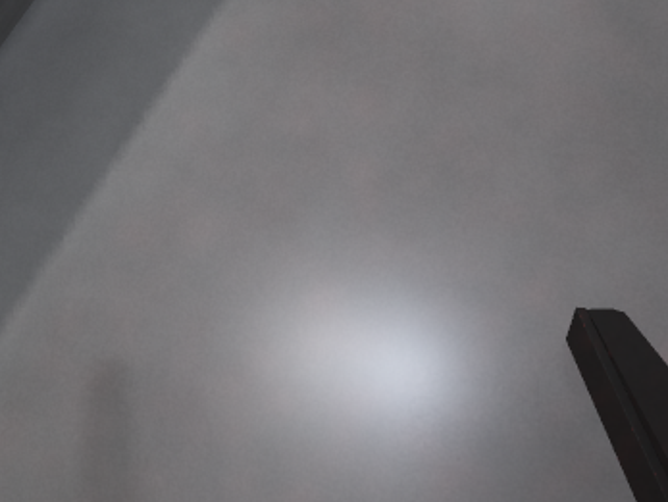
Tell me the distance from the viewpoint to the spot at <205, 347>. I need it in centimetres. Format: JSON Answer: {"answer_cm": 18.8}
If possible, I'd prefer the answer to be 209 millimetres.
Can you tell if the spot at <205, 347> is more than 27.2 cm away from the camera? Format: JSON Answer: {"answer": false}
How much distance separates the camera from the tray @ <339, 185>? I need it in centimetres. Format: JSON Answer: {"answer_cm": 19.2}
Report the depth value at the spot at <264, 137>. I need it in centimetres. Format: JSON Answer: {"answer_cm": 19.7}
